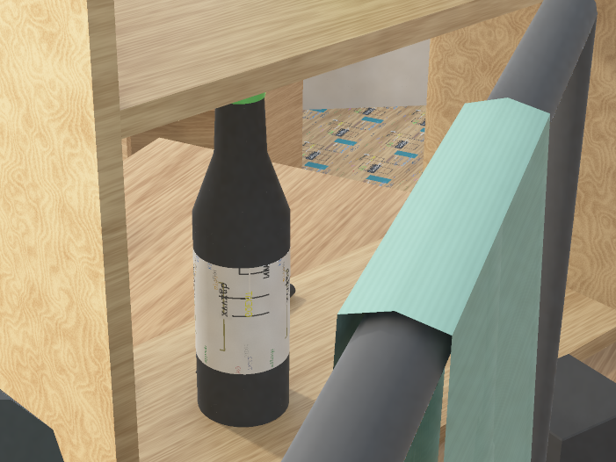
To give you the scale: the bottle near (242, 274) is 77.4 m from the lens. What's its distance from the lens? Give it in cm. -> 77.4 m can't be right. It looks like about 77.4 centimeters.
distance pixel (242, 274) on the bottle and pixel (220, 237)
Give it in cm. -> About 2.7 centimeters.
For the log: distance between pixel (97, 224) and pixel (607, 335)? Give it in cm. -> Straight line: 47.8 centimeters.
